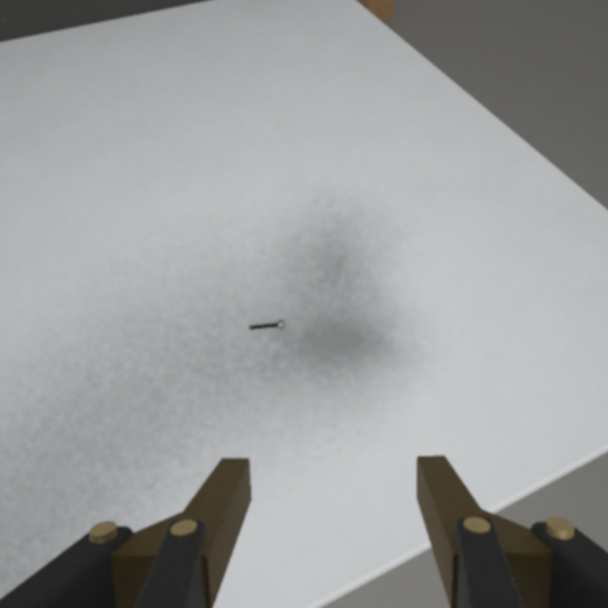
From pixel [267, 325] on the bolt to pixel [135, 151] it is 27 cm.
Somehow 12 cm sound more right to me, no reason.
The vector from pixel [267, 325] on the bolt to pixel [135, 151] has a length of 27 cm.
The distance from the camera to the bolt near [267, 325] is 34 cm.
